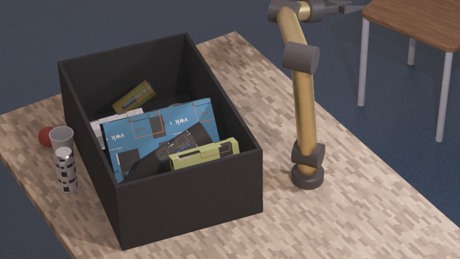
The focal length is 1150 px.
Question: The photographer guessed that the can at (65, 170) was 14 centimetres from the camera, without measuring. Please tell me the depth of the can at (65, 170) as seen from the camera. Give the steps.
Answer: Real size: about 5.1 cm
Opposite edges: (56, 171), (75, 169)
Size in the image = sqrt((75 - 56)^2 + (171 - 169)^2) = 19 px
Distance from the camera = focal length * real size / size in the image = 1150 * 5.1 / 19 = 308.7 cm
